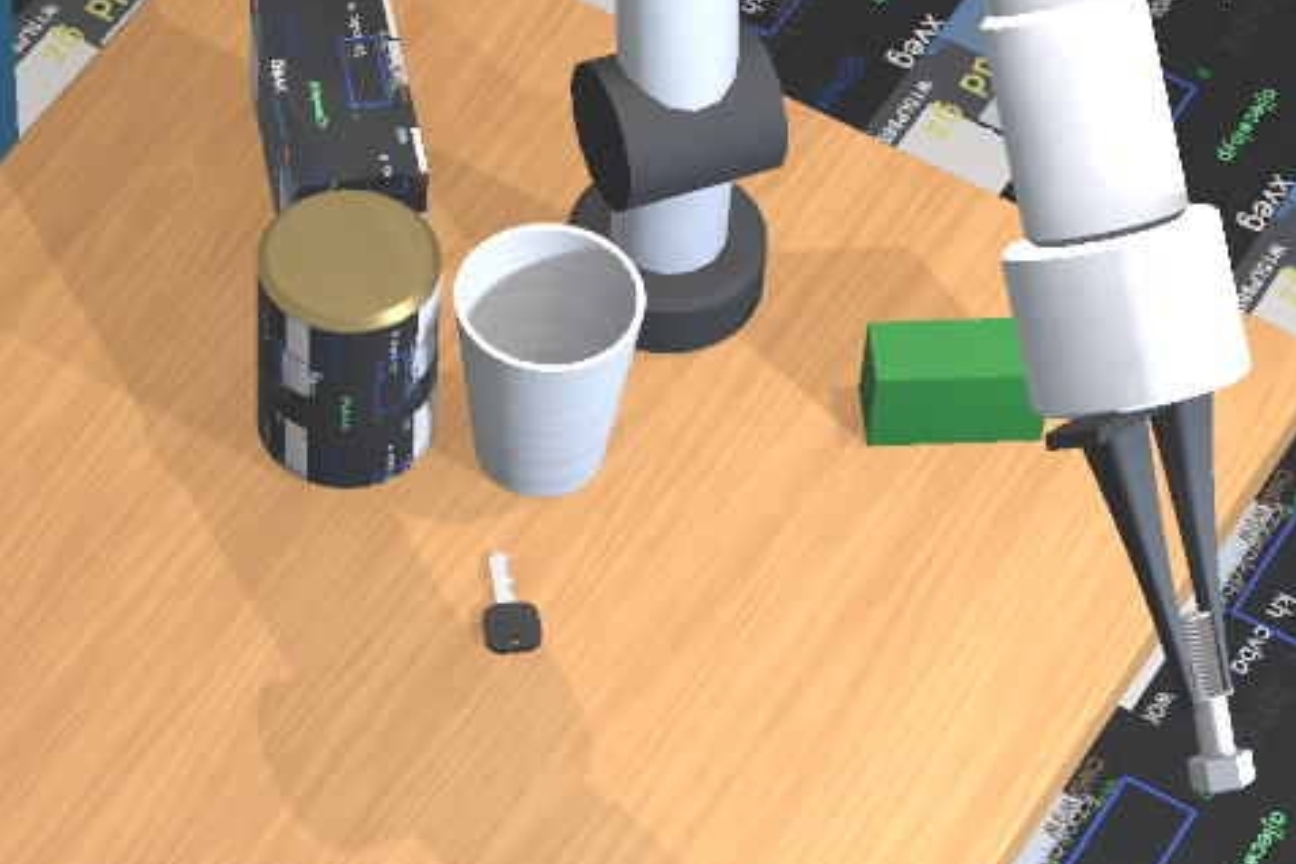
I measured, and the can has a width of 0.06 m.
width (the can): 0.06 m.
